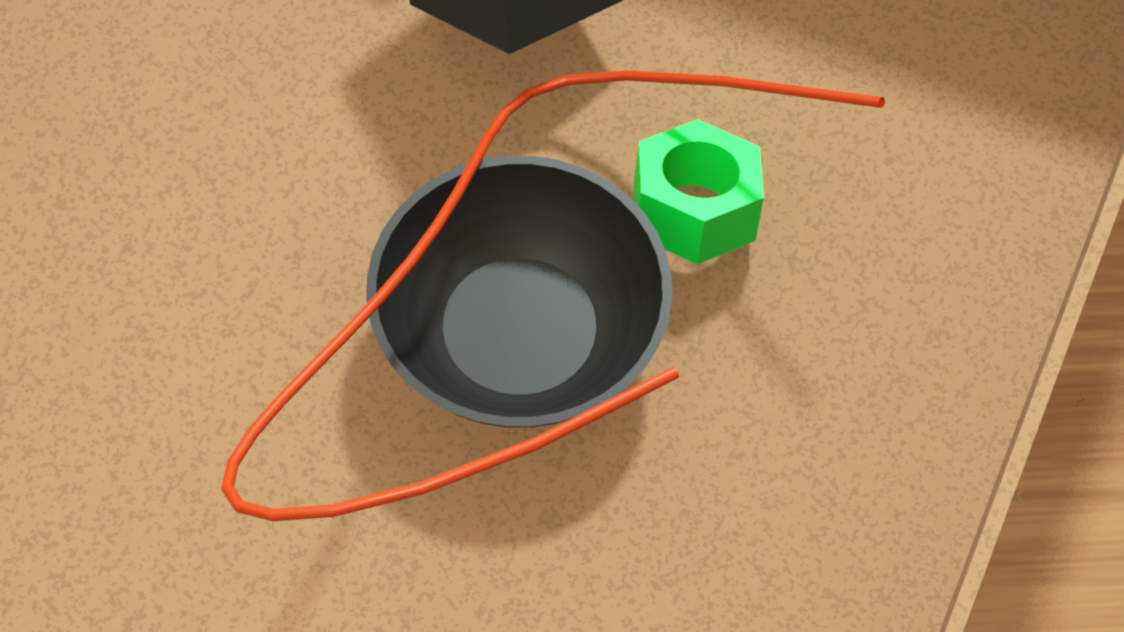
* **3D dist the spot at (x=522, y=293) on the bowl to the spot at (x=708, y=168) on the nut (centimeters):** 7.3
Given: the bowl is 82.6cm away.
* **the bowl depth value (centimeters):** 82.6
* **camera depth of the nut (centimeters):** 84
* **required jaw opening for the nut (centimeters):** 4
